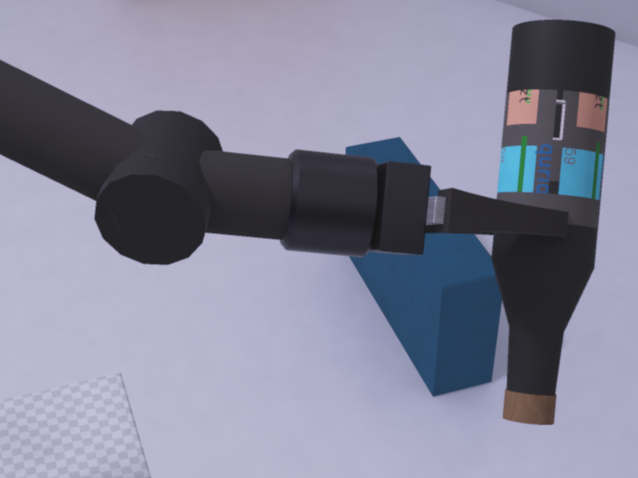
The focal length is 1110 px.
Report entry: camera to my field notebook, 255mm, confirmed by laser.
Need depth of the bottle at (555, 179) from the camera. Estimated at 623mm.
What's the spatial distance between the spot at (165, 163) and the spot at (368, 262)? roughly 1627mm
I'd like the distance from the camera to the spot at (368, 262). That's 2200mm.
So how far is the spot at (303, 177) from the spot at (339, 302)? They're about 1615mm apart.
